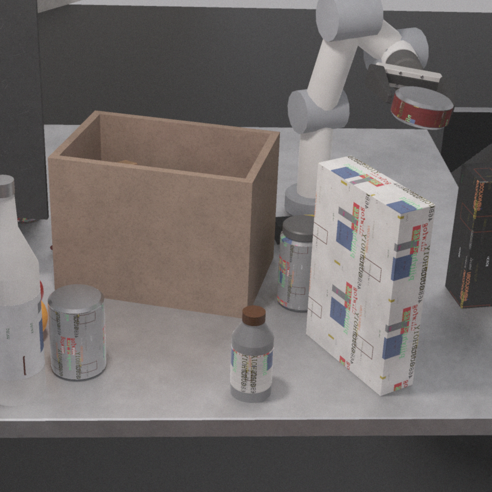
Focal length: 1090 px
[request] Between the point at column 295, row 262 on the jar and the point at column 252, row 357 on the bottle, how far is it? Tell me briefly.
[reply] Somewhere around 0.8 ft.
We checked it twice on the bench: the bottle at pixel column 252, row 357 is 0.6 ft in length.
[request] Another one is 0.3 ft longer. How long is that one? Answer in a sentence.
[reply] That would be 0.9 ft.
